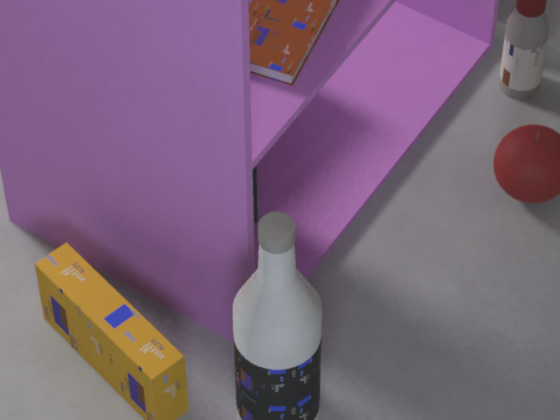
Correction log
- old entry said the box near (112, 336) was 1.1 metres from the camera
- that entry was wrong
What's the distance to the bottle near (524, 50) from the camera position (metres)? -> 1.98 metres
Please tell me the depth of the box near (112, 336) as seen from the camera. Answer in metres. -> 1.75 metres
